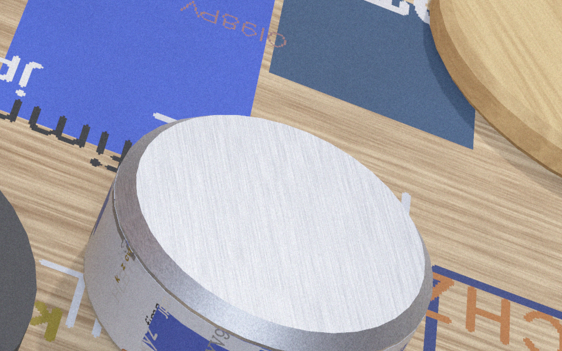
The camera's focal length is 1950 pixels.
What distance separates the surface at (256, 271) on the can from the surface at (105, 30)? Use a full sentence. Going straight from the surface at (256, 271) on the can to the surface at (105, 30) covers 13.8 centimeters.
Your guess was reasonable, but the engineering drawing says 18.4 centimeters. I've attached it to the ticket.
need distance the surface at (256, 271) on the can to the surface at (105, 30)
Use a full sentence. The 3D distance between the surface at (256, 271) on the can and the surface at (105, 30) comes to 18.4 centimeters.
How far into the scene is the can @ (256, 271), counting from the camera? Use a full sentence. Along the camera's viewing axis, the can @ (256, 271) is 62.7 centimeters out.
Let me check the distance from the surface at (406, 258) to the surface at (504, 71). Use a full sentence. Measured point to point, the surface at (406, 258) and the surface at (504, 71) are 18.8 centimeters apart.
